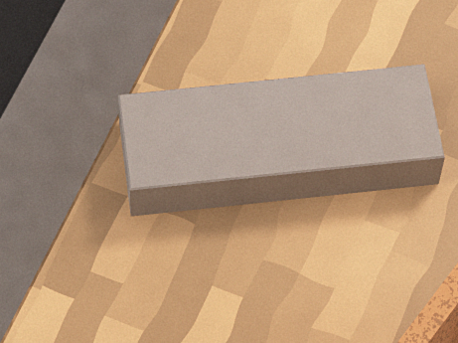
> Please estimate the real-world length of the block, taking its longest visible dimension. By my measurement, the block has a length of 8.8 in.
8.8 in
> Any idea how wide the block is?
3.4 in
